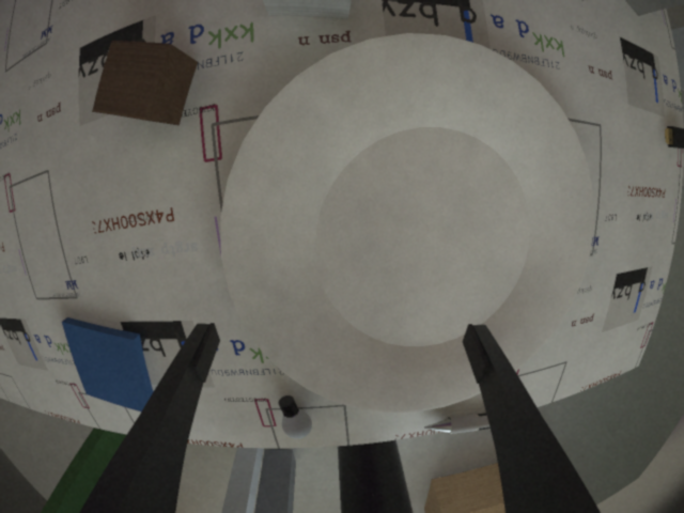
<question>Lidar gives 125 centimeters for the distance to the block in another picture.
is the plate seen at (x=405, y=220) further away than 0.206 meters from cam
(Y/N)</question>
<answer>N</answer>
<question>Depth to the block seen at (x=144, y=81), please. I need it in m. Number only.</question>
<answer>0.111</answer>
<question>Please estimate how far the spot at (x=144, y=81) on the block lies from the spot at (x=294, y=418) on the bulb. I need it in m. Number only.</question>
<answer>0.221</answer>
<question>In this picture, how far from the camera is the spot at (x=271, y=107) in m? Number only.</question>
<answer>0.141</answer>
